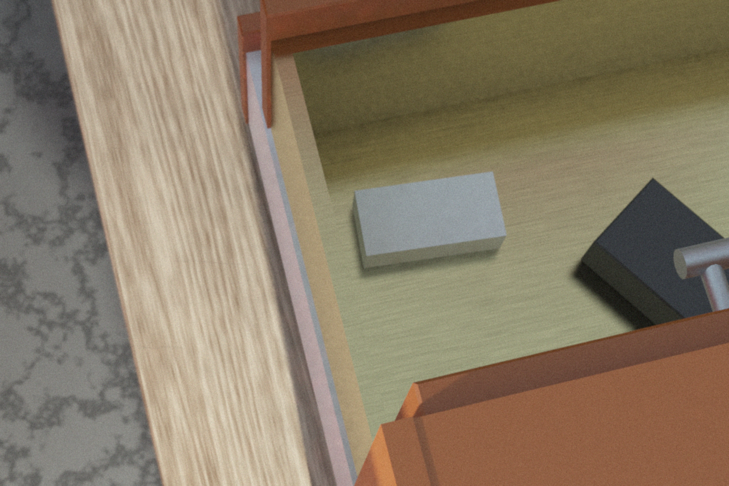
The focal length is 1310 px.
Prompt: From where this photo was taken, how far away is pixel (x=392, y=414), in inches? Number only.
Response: 24.8

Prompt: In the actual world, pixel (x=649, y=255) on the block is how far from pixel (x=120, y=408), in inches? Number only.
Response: 44.7

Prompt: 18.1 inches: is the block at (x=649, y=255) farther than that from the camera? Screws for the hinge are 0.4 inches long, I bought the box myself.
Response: yes

